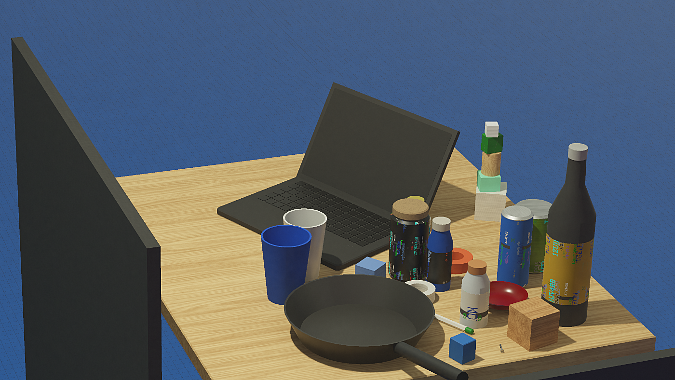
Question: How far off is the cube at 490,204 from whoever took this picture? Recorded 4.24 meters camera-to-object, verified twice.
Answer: 4.24 meters

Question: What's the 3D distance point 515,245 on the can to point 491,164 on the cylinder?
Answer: 0.34 meters

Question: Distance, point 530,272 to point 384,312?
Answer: 0.36 meters

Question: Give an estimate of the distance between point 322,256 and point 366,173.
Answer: 0.31 meters

